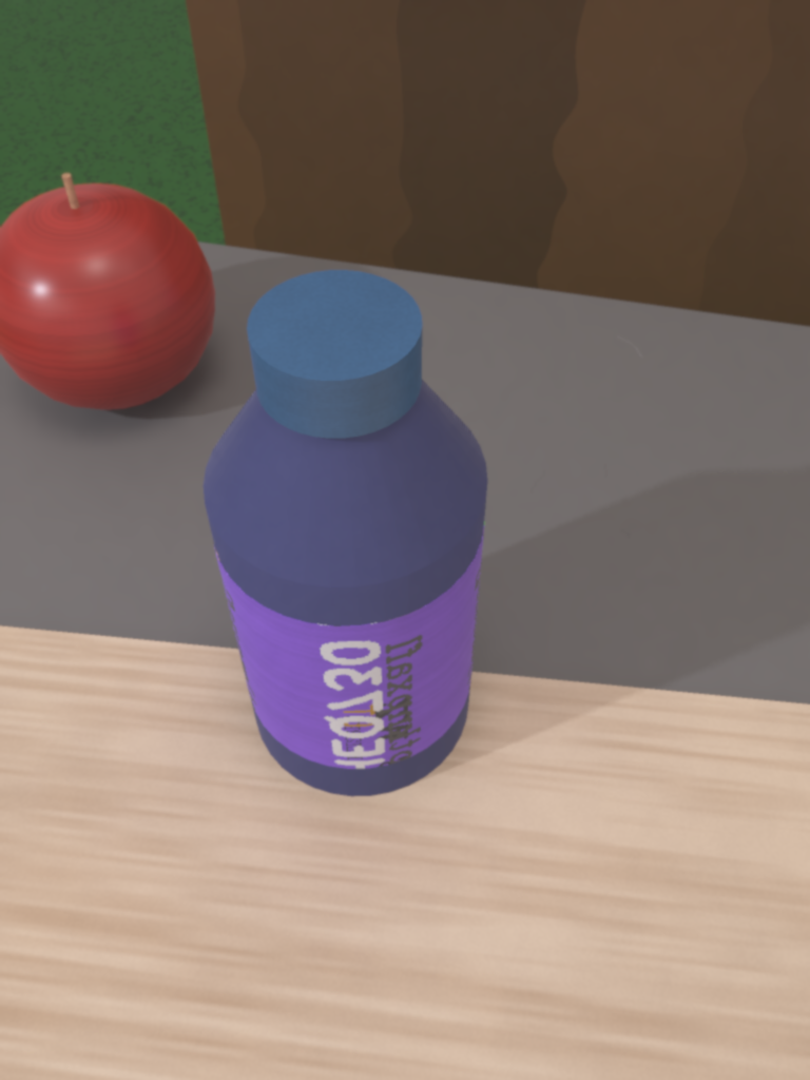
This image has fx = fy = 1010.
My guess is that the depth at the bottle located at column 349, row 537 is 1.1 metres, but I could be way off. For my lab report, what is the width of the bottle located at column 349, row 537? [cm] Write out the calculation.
Distance from the camera ~ 19.8 cm
Edge pixels: (210, 523), (482, 542)
Apparent size = sqrt((482 - 210)**2 + (542 - 523)**2) = 273 px
Real size = distance from the camera * apparent size / focal length = 19.8 * 273 / 1010 = 5.4 cm
